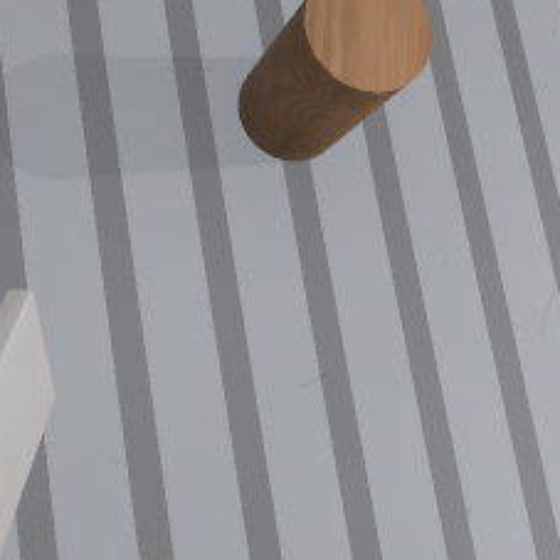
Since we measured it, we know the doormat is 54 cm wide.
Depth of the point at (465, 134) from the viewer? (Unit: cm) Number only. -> 28
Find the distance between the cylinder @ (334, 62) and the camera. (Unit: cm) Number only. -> 21
